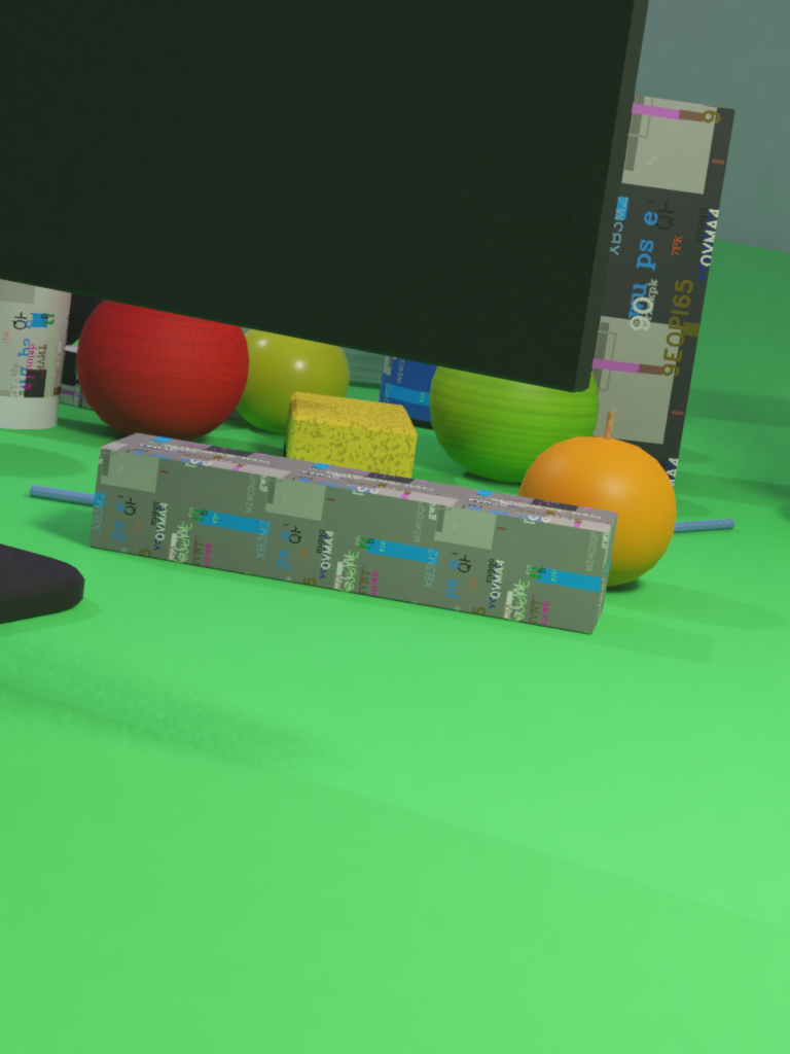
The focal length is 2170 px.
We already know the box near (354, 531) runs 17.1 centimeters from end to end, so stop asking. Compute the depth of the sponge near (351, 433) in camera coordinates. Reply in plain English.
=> The sponge near (351, 433) has a depth from the camera of 90.4 centimeters.
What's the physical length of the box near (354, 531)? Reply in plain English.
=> The overall length of the box near (354, 531) works out to 17.1 centimeters.
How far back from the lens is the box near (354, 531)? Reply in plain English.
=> The distance from the camera to the box near (354, 531) is 70.5 centimeters.
